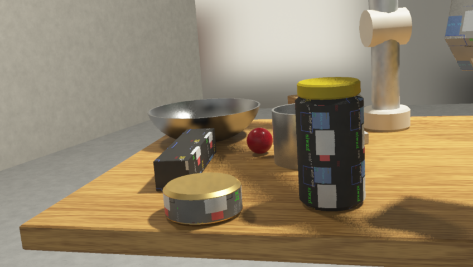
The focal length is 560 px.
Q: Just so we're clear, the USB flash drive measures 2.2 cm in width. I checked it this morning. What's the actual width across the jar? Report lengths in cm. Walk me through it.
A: Distance from the camera ≈ 58.9 cm
Opposite edges: (297, 144), (364, 143)
Size in the image = √((364 − 297)² + (144 − 143)²) = 67 px
Real size = distance from the camera × size in the image / focal length = 58.9 × 67 / 560 = 7.0 cm
